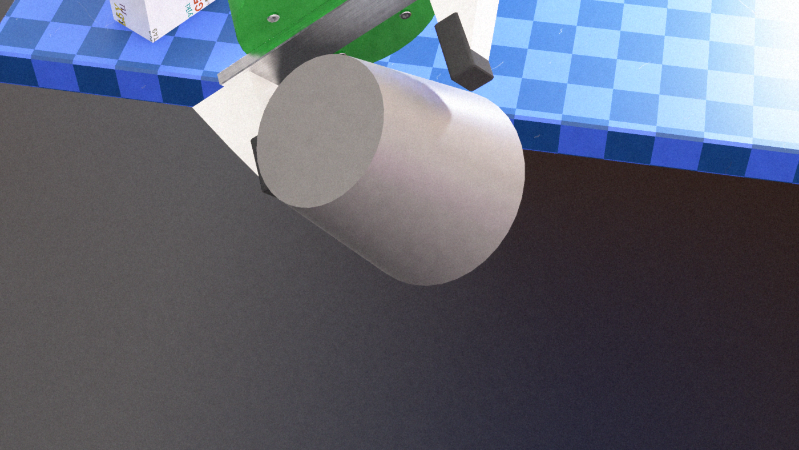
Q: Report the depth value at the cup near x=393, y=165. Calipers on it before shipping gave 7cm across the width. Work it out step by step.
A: Real size = 7.0 cm, as given
Edges: (362, 256), (416, 76)
Apparent size = √((416 - 362)² + (256 - 76)²) = 188 px
Focal length ≈ 1300 px
Depth = focal length · real size / apparent size = 1300 · 7.0 / 188 = 48.4 cm
